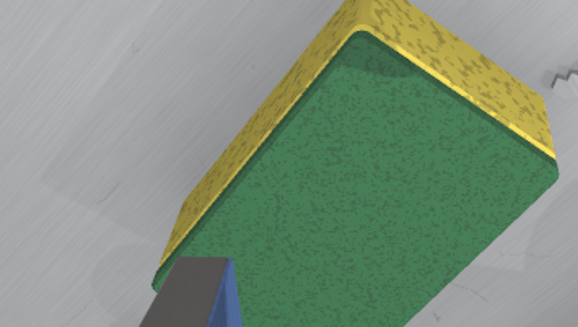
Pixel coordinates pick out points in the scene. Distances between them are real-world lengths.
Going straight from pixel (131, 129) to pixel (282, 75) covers 4.7 centimetres.
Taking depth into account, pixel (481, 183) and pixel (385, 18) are 4.6 centimetres apart.
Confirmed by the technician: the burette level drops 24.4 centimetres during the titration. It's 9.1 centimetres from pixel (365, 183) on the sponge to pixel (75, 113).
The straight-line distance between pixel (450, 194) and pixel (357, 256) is 3.1 centimetres.
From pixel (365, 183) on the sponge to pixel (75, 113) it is 9.1 centimetres.
